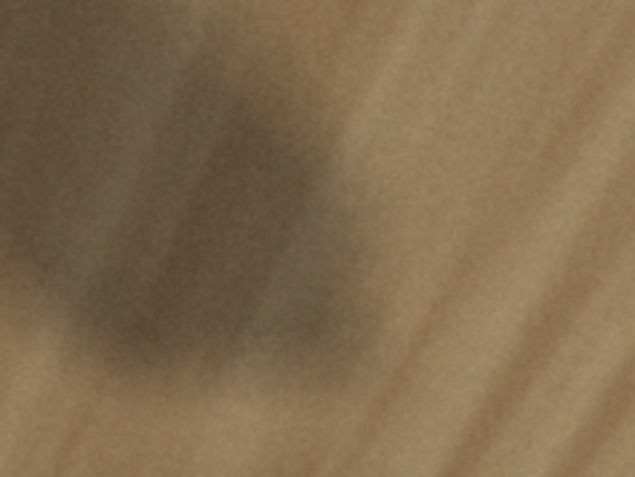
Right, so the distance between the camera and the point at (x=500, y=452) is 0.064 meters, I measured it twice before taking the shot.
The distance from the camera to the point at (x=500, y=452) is 0.064 meters.
